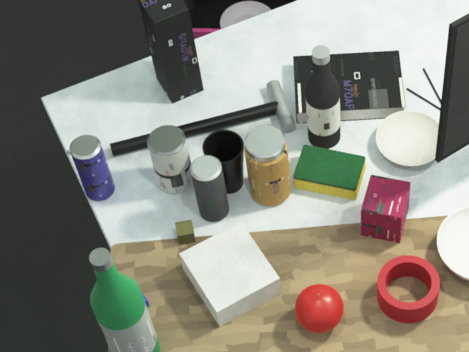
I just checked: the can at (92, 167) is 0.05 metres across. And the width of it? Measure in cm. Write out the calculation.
Actual size ≈ 5.0 cm (your figure)
Answer: 5.0 cm
